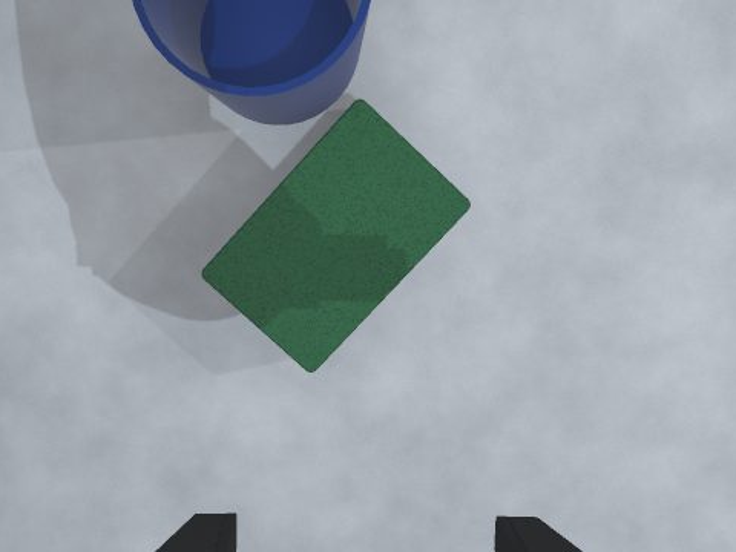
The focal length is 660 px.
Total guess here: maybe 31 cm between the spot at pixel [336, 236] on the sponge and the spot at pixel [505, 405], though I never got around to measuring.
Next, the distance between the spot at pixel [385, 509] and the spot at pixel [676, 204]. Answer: It's about 22.6 cm.
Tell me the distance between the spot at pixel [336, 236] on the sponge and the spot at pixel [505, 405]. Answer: Close to 13.7 cm.
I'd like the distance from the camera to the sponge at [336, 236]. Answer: 31.3 cm, roughly.
